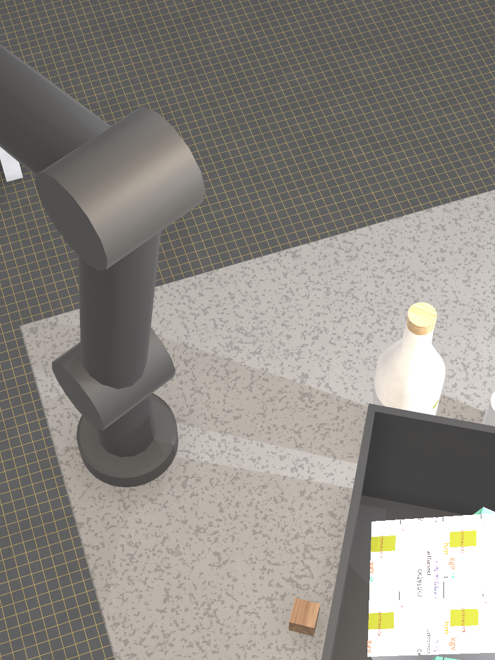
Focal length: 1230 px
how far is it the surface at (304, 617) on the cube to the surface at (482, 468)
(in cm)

It's about 25.9 cm.

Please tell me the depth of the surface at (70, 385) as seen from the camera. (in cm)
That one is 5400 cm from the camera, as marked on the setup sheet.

Roughly 134.9 cm. The 5400 cm figure must have the wrong number or unit.

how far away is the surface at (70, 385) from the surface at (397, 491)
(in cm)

Roughly 40.7 cm in a straight line.

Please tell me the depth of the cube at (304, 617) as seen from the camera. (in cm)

About 138 cm from the camera.

